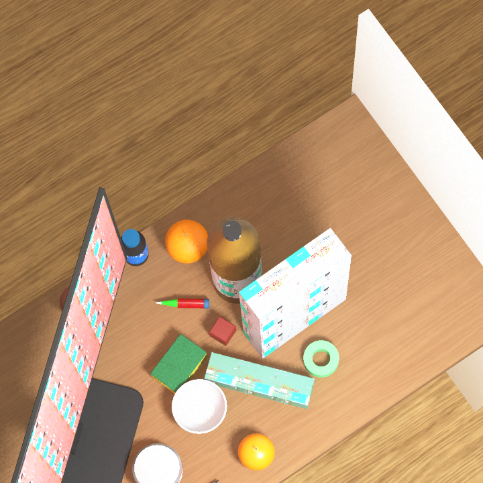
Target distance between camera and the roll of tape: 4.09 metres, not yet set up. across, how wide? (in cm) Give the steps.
Depth ≈ 299.7 cm
Edge pixels: (304, 355), (338, 362)
Size in pixels = √((338 - 304)² + (362 - 355)²) = 35 px
Focal length ≈ 1720 px
Actual size = depth · size in pixels / focal length = 299.7 · 35 / 1720 = 6.1 cm
